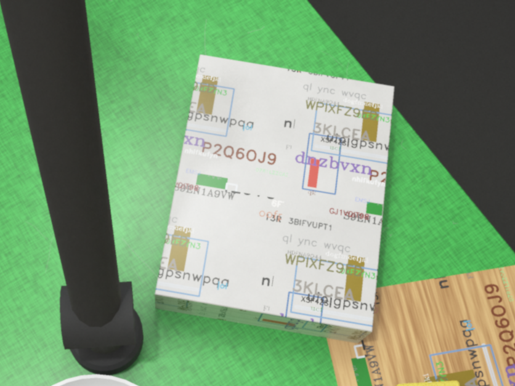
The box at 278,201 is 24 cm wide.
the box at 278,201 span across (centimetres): 24
